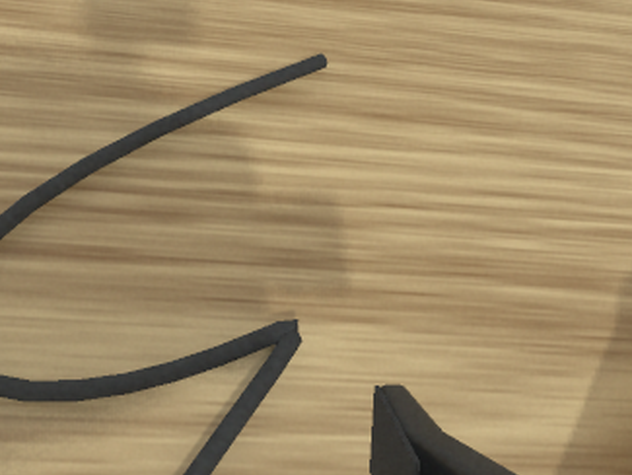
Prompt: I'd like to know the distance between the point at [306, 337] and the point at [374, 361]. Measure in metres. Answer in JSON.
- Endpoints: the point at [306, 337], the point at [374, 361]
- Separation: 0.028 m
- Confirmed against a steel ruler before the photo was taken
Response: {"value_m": 0.028}

